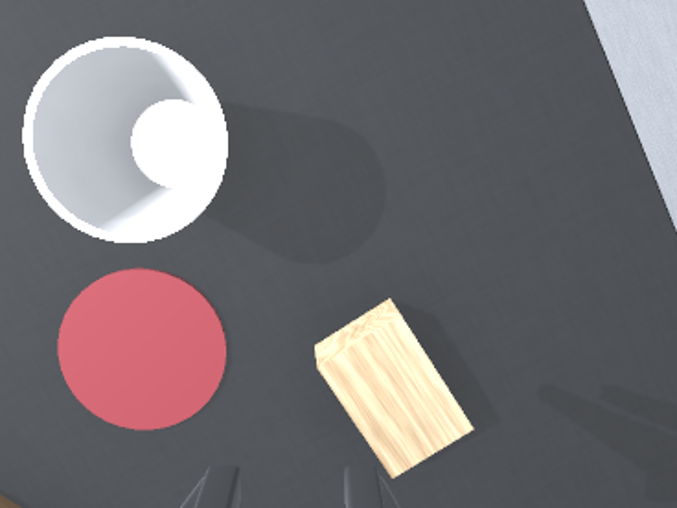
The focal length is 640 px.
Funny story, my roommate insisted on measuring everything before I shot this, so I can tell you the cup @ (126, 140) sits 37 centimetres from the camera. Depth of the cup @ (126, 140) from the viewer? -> 37 centimetres
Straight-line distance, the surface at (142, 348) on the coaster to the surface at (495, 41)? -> 29 centimetres
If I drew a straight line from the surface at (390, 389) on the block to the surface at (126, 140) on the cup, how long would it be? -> 21 centimetres
